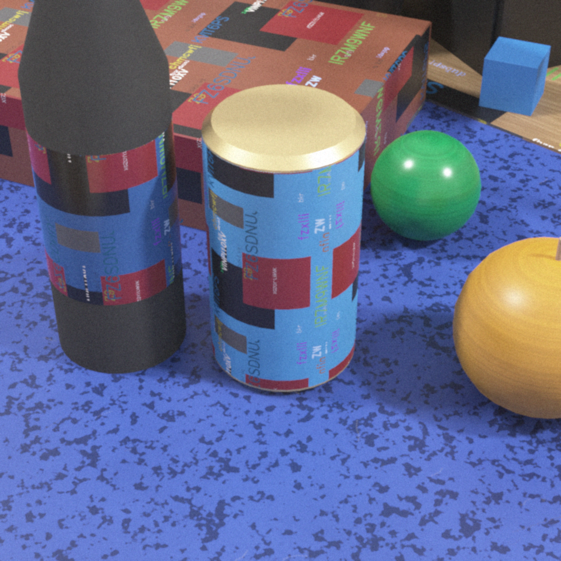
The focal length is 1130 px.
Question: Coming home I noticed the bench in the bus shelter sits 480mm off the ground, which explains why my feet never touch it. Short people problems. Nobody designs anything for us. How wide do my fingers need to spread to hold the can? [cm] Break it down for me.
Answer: Distance from the camera: about 47.3 cm
Edge pixels: (206, 238), (360, 238)
Size in the image = 360 - 206 = 154 px
True size = distance from the camera * size in the image / focal length = 47.3 * 154 / 1130 = 6.4 cm
